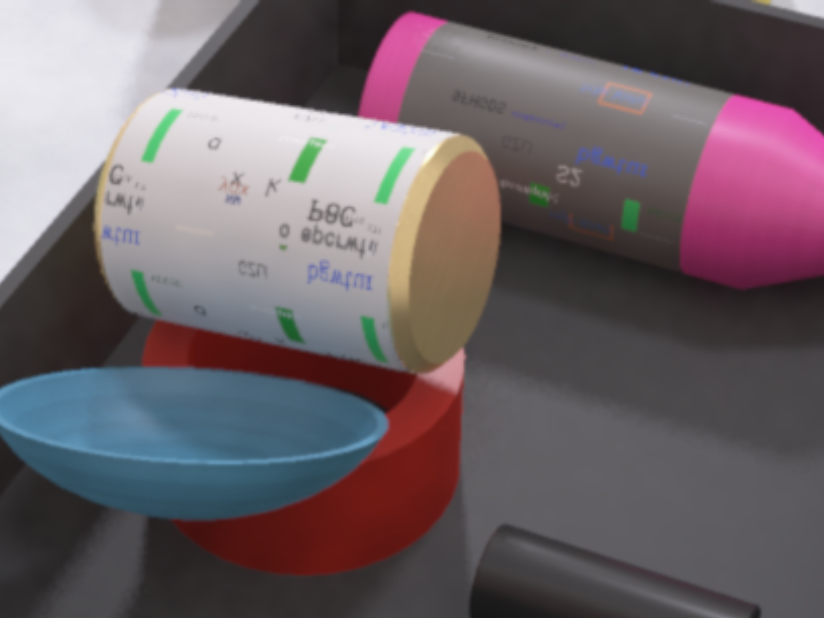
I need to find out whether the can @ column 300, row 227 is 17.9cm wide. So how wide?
7.2cm

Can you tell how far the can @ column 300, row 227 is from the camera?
70.3cm

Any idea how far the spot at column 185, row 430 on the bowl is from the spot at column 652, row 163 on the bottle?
20.3cm

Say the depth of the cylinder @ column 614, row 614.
71.2cm

